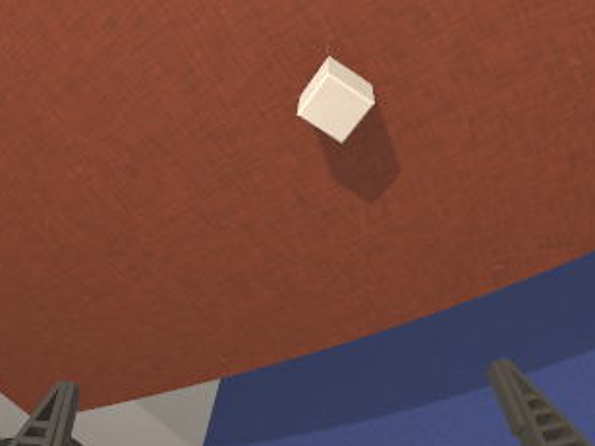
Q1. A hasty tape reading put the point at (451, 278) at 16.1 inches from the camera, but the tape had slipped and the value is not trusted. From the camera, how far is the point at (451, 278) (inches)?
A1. 13.8

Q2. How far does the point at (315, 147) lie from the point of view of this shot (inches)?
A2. 11.8

